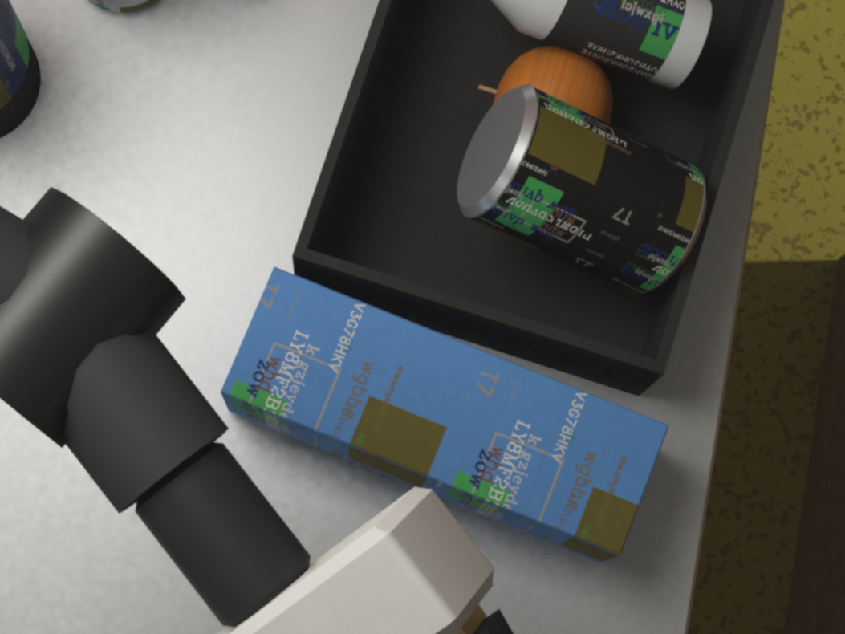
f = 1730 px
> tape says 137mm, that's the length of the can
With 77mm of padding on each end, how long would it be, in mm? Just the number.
291
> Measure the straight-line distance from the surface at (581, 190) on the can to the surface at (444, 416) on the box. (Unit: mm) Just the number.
146
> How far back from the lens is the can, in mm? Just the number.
928
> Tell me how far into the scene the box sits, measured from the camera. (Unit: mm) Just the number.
958
